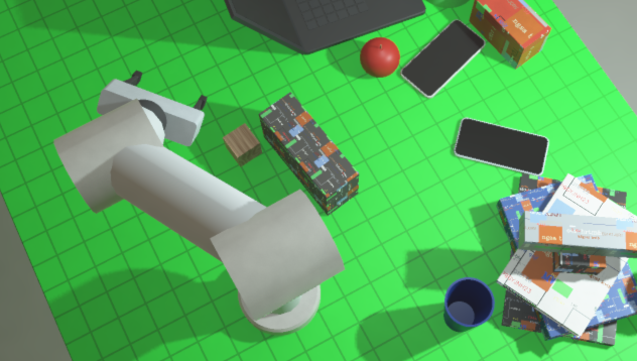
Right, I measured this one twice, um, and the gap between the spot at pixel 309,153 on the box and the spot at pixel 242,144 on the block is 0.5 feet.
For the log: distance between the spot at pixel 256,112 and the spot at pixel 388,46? 1 foot.
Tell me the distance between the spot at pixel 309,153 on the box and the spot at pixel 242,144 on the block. 0.5 feet.
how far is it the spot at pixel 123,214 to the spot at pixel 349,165 1.5 feet.
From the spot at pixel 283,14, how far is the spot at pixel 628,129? 2.4 feet.
